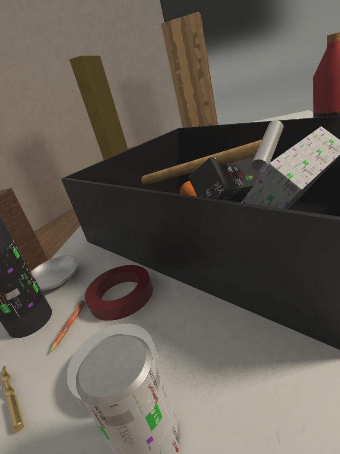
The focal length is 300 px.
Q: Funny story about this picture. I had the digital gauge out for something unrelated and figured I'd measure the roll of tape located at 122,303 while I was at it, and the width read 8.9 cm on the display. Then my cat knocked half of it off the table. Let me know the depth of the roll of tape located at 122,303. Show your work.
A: Physical size = 8.9 cm (as stated)
Edge pixels: (88, 307), (150, 278)
Size in pixels = √((150 - 88)² + (307 - 278)²) = 68 px
Distance from the camera = focal length · physical size / size in pixels = 300 · 8.9 / 68 = 39.3 cm
